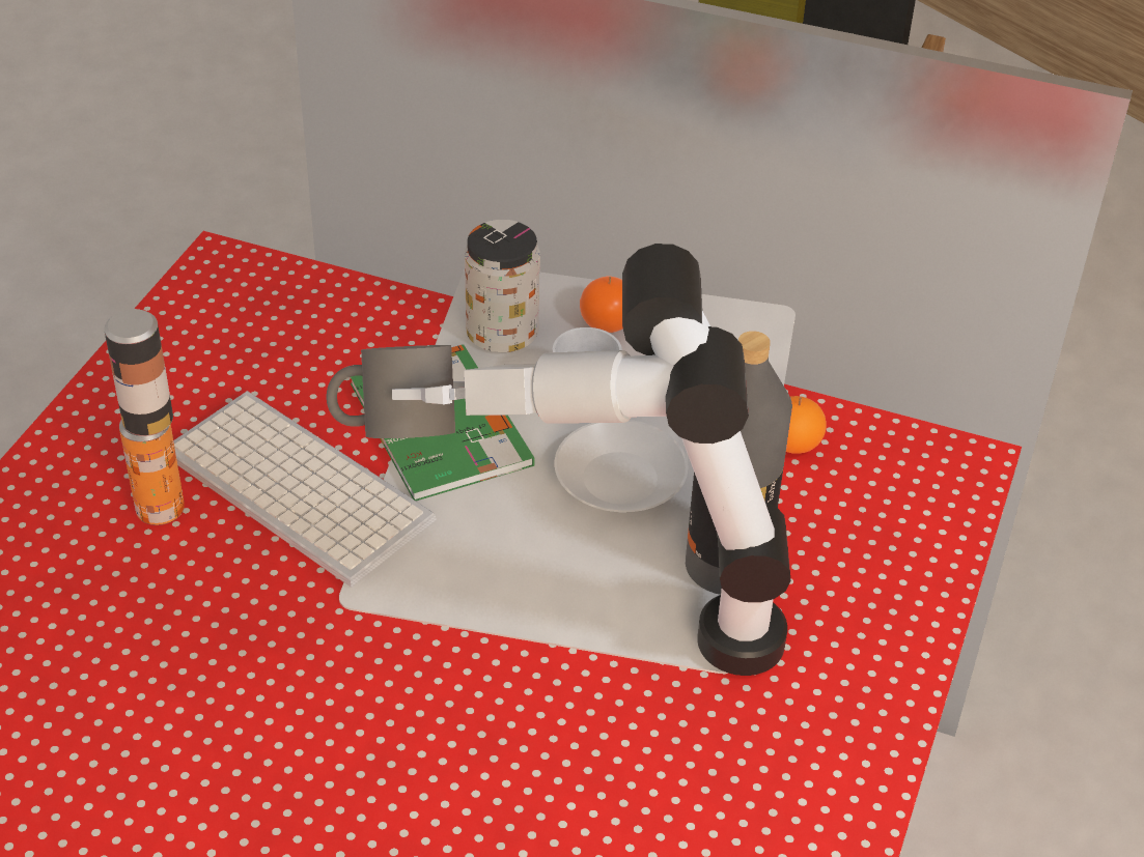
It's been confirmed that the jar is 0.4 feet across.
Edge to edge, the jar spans 0.4 feet.
